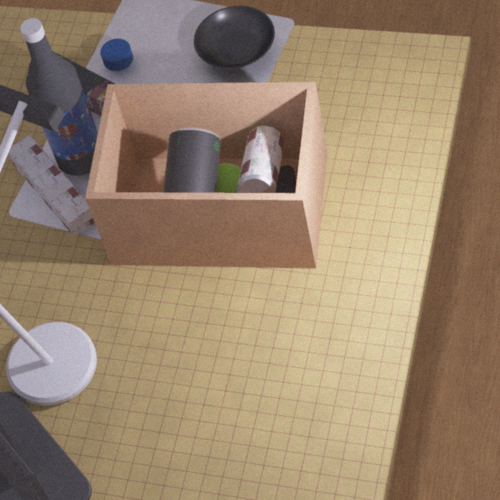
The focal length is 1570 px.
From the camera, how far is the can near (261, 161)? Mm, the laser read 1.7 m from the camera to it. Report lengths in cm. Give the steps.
Depth = 170.0 cm (your figure)
There's nothing to calculate: the depth is 170.0 cm.
